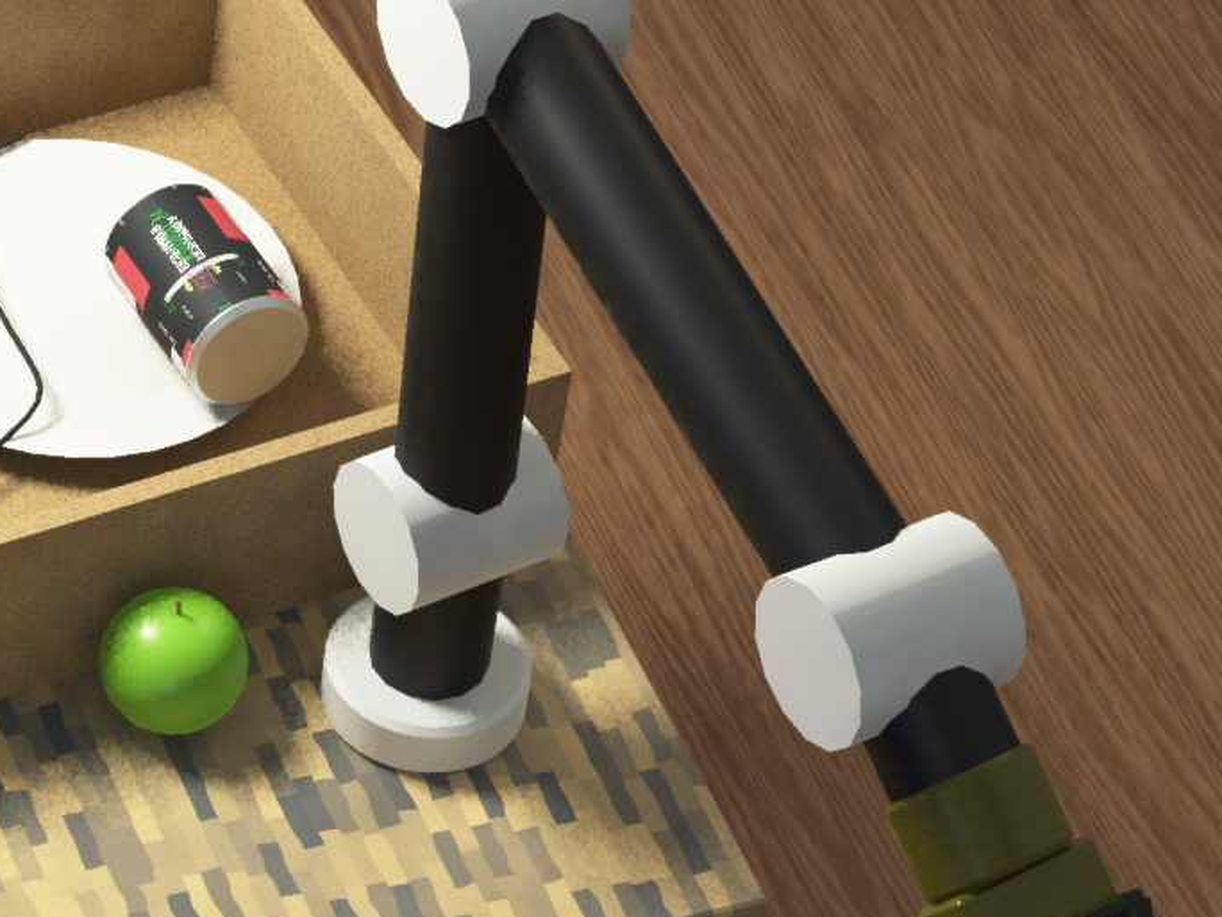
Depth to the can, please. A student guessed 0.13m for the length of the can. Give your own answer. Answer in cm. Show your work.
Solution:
Physical size ≈ 12.6 cm
Edge pixels: (136, 202), (274, 387)
Size in the image = sqrt((274 - 136)^2 + (387 - 202)^2) = 231 px
Focal length ≈ 5980 px
Distance from the camera = focal length * physical size / size in the image = 5980 * 12.6 / 231 = 326.2 cm
